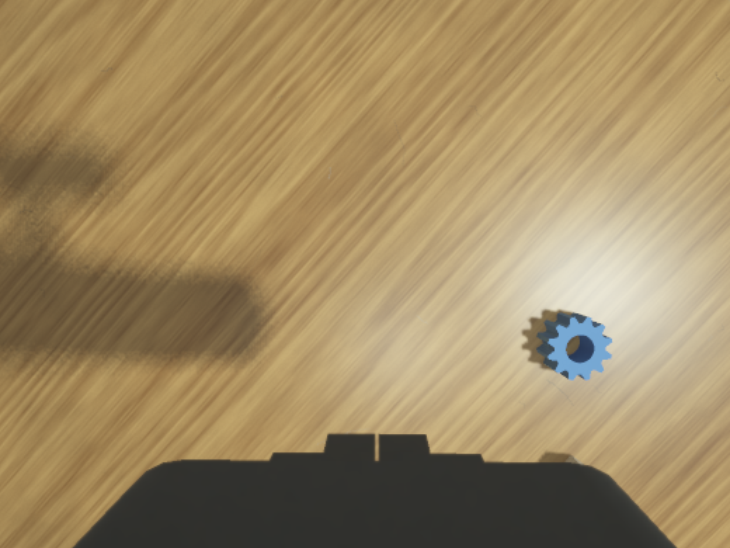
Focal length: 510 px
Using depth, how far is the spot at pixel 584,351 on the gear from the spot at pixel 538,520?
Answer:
23.9 centimeters
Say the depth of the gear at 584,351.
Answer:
28.6 centimeters
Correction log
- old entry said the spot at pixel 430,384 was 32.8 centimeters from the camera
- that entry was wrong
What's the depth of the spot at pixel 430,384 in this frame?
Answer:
29.9 centimeters
